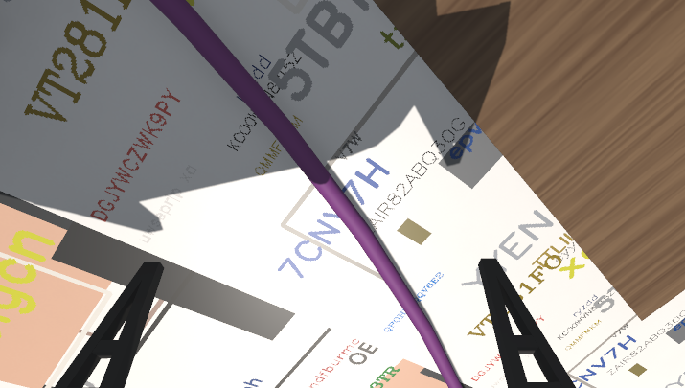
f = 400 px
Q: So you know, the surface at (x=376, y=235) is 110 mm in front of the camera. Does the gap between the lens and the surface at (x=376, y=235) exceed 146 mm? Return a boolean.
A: false
